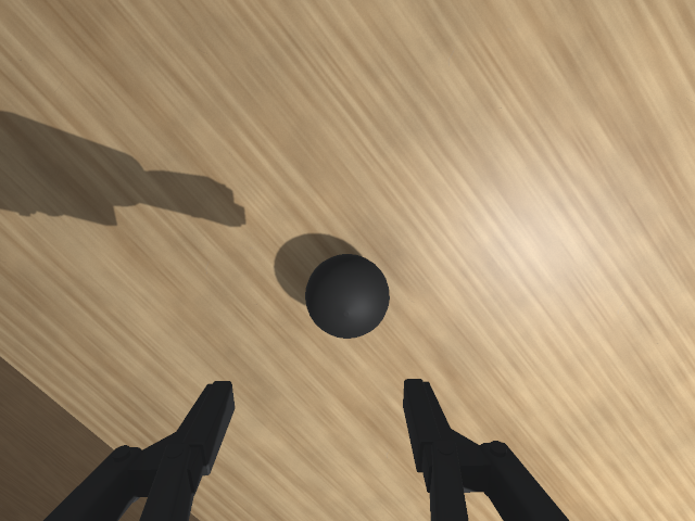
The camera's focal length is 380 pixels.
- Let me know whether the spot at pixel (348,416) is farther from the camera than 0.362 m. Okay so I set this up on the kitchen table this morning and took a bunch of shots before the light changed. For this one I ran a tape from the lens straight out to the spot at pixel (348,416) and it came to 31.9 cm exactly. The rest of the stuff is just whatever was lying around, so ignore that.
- Nope.
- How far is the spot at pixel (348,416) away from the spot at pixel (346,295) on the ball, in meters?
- Straight line: 0.143 m.
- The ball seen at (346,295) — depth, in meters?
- It's 0.227 m away.
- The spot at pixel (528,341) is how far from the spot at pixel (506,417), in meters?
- It comes to 0.072 m.
